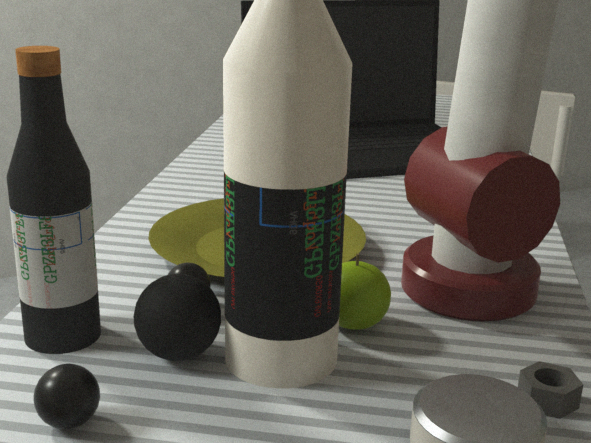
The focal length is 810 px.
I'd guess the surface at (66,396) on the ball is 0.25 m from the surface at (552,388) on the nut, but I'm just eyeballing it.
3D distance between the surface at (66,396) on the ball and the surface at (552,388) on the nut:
0.331 m
